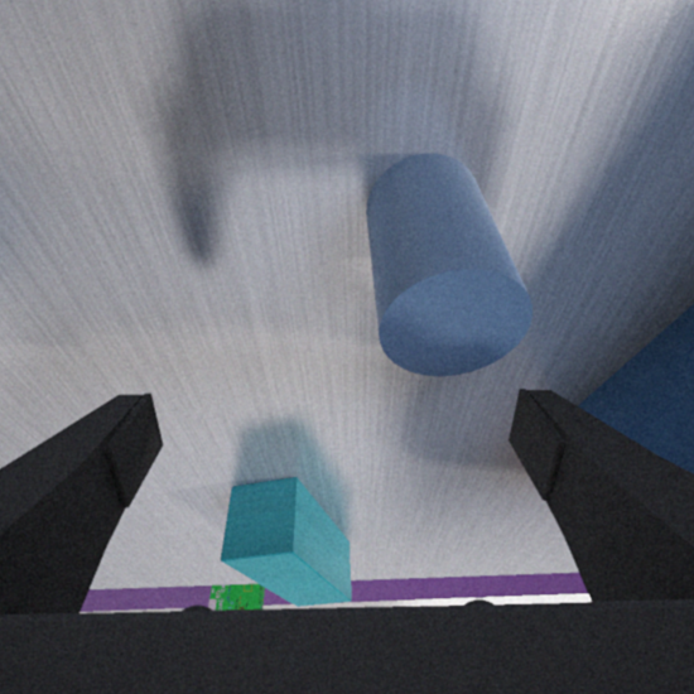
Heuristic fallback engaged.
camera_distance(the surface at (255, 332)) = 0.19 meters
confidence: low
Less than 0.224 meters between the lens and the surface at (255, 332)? Yes
